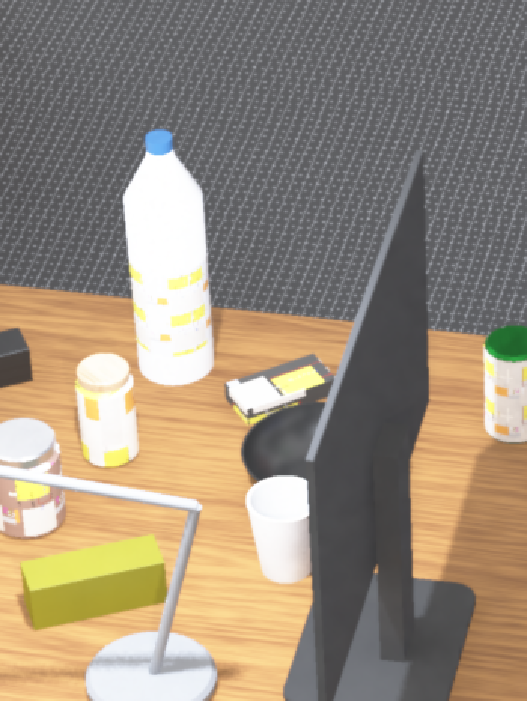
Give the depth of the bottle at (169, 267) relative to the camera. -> 3.9 m
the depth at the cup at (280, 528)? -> 3.64 m
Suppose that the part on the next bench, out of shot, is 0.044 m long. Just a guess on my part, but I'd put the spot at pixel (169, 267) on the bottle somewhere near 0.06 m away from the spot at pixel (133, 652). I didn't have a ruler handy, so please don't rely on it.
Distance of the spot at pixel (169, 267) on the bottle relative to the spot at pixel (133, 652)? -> 0.51 m
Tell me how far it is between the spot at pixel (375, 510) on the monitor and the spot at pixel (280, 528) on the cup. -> 0.21 m
